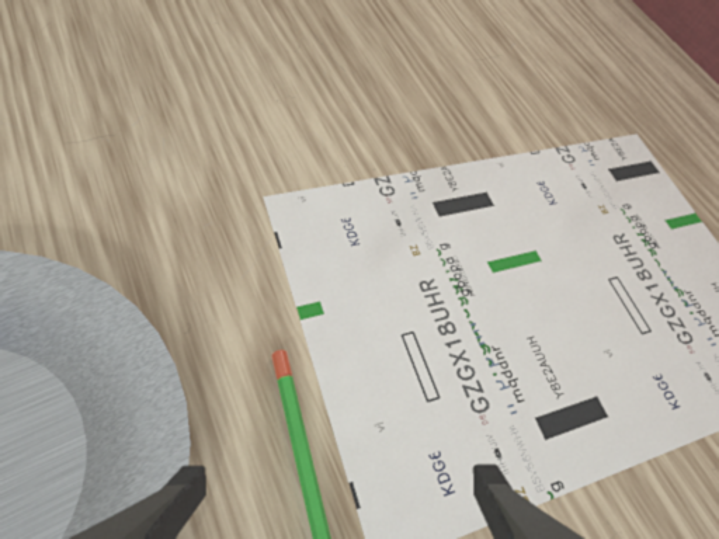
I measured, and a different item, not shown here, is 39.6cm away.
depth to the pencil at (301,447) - 23.4cm
